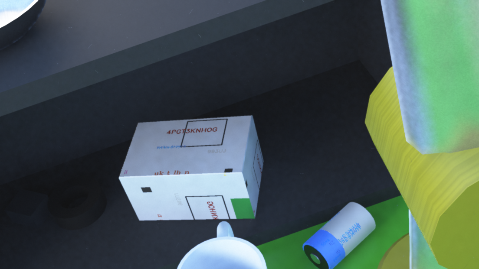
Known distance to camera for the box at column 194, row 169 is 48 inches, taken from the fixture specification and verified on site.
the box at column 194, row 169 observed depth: 48 inches
